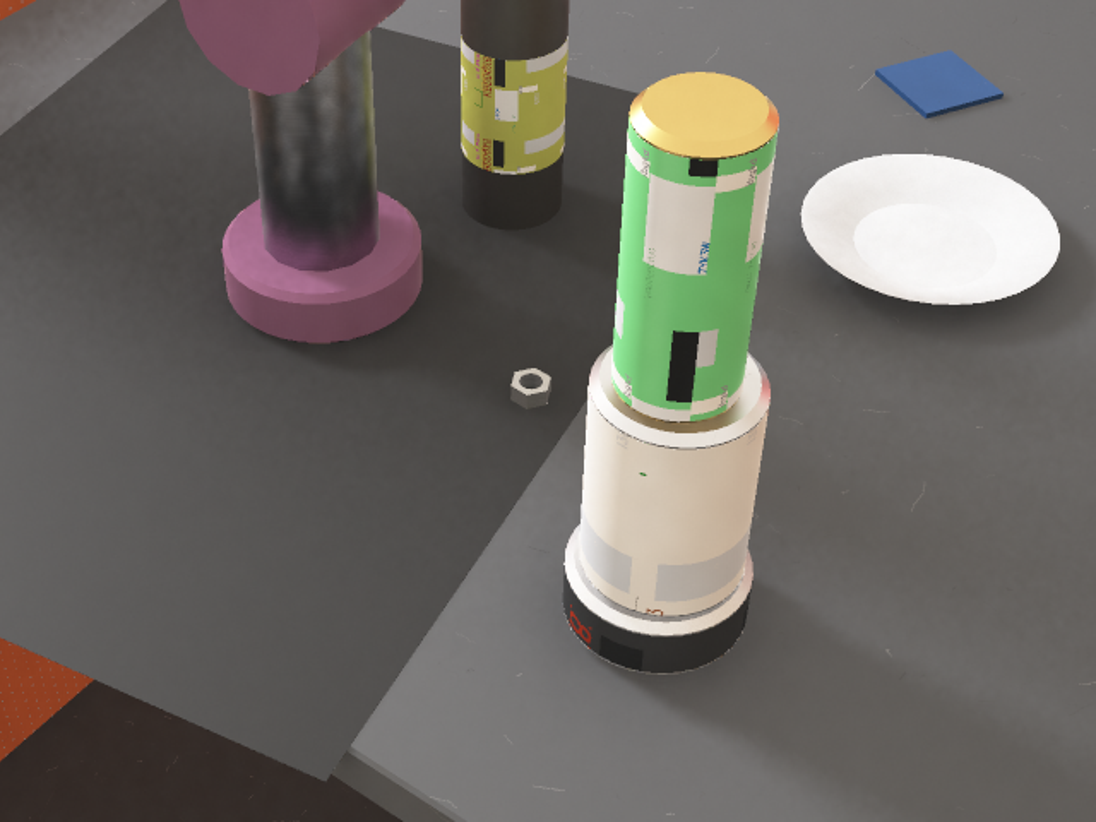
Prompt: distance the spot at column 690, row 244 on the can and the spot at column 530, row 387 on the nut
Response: 12 in

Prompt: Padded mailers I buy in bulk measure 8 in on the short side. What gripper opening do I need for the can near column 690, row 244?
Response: 2 in

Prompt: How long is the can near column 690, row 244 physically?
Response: 5 in

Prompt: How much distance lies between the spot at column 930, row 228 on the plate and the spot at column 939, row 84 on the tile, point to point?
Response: 6 in

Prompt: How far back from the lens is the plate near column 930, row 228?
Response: 40 in

